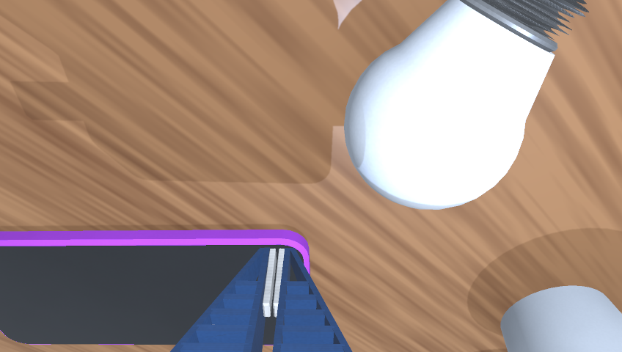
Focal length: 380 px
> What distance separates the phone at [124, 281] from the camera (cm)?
The phone at [124, 281] sits about 16.4 cm away.
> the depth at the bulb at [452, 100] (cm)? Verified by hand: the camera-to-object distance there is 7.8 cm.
It's 7.8 cm, as stated.
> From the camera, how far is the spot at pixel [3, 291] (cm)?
It's 17 cm away.
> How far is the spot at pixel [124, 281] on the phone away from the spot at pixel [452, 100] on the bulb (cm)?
Straight line: 15.4 cm.
